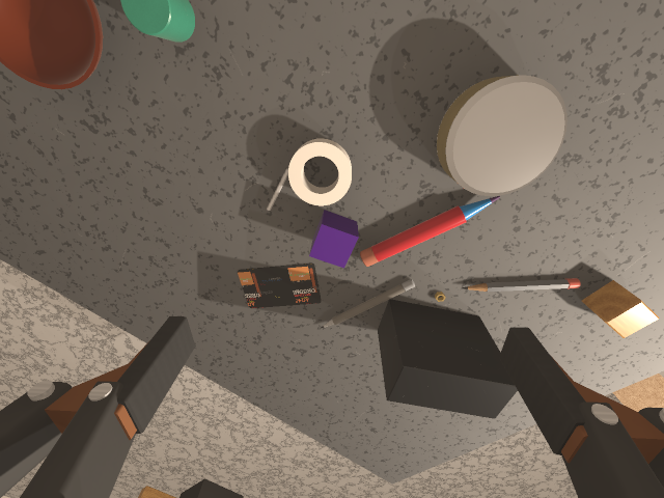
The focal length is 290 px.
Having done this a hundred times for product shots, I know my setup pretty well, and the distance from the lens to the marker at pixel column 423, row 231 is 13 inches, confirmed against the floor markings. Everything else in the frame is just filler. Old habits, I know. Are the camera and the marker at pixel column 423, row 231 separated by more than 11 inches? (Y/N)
Y
